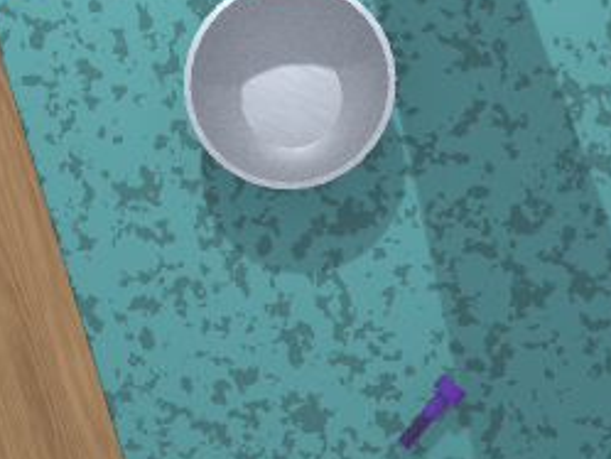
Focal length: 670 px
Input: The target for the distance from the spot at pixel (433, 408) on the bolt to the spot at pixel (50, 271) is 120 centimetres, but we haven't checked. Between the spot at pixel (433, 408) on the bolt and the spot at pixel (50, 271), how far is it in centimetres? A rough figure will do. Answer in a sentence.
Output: The distance from the spot at pixel (433, 408) on the bolt to the spot at pixel (50, 271) is 108 centimetres.
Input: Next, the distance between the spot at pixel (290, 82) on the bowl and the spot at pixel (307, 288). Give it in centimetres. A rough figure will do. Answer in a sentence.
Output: The vector from the spot at pixel (290, 82) on the bowl to the spot at pixel (307, 288) has a length of 10 centimetres.
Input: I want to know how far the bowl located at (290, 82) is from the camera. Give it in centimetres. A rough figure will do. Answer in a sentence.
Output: The range from the camera to the bowl located at (290, 82) is 33 centimetres.
